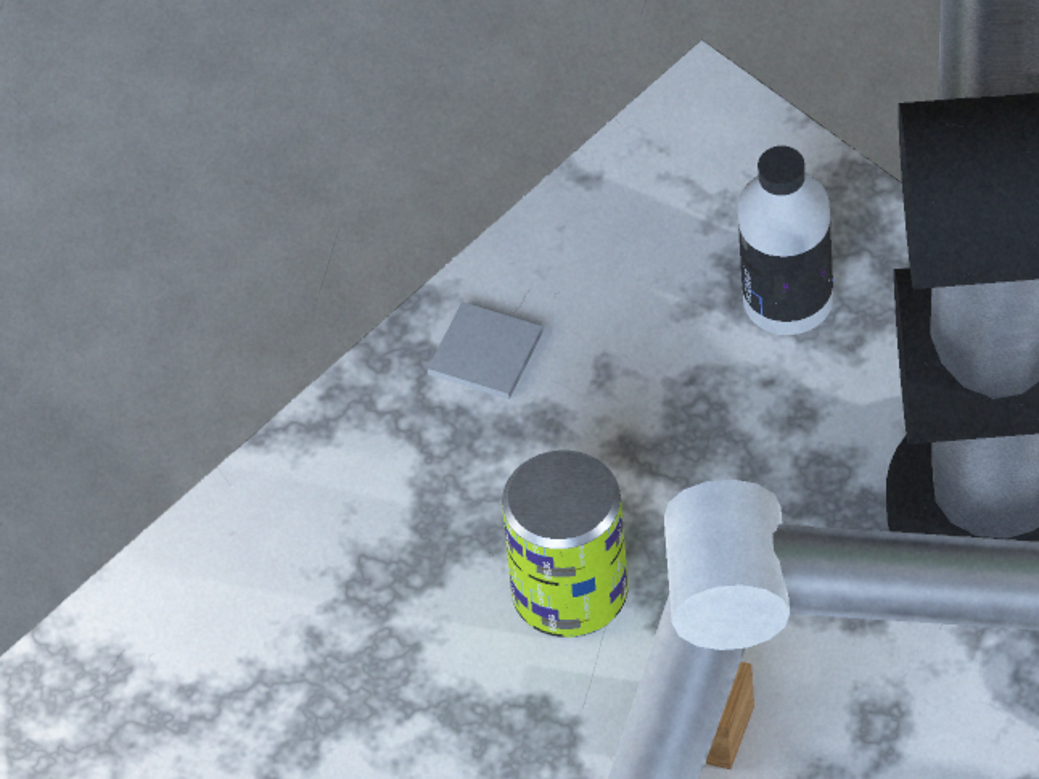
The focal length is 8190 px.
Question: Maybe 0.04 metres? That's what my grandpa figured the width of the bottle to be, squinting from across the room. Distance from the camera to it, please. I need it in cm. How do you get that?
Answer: Actual size ≈ 5.8 cm
Opposite edges: (740, 242), (830, 238)
Apparent size = √((830 - 740)² + (242 - 238)²) = 90 px
Depth = focal length × actual size / apparent size = 8190 × 5.8 / 90 = 527.8 cm
